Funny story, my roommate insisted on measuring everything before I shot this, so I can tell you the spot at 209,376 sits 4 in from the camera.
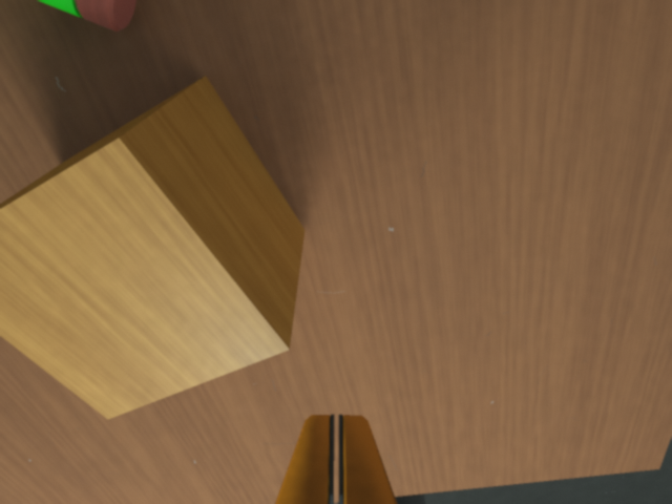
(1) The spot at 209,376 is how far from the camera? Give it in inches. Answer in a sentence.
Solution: It's 4 in away.
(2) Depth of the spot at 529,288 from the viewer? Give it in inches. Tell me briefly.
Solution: Depth: 6.2 in.
